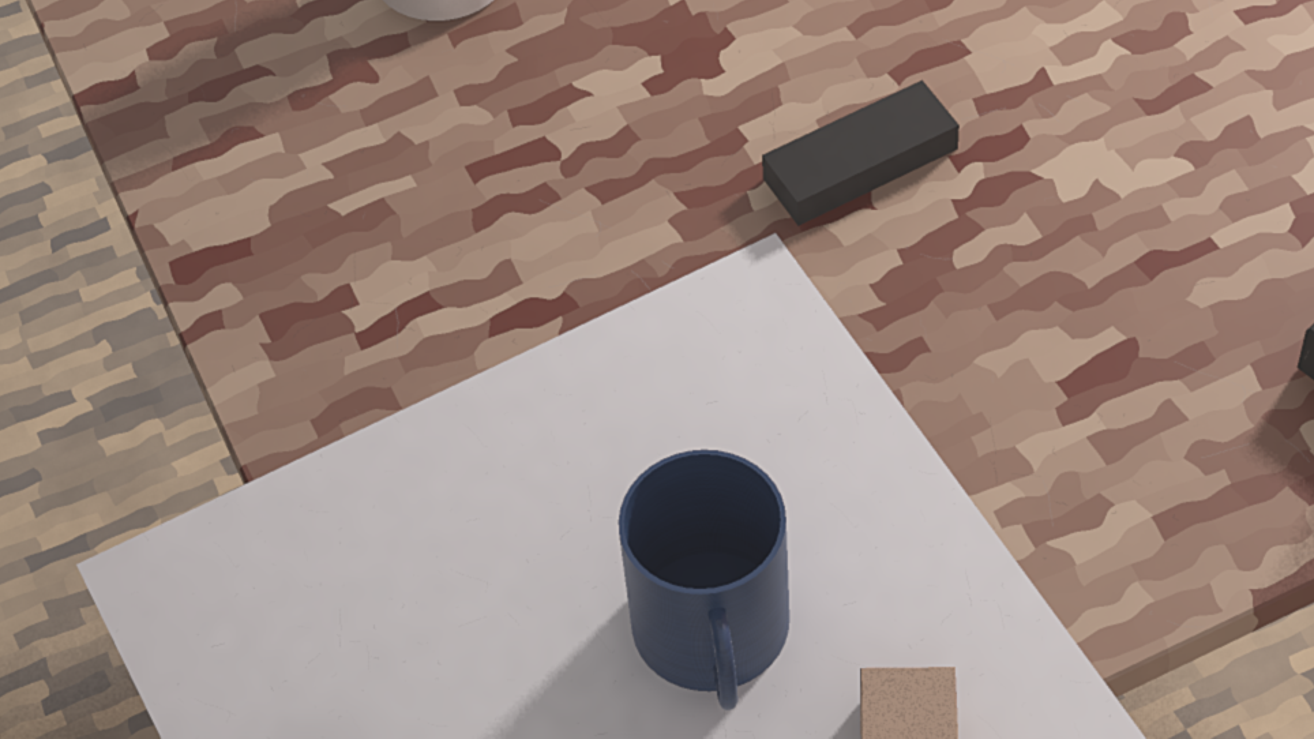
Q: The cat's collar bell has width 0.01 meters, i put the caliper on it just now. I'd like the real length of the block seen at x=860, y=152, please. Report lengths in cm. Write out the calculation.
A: Distance ≈ 171.7 cm
Endpoints: (774, 193), (946, 110)
Apparent size = √((946 − 774)² + (193 − 110)²) = 191 px
Focal length ≈ 2700 px
True size = distance × apparent size / focal length = 171.7 × 191 / 2700 = 12.1 cm
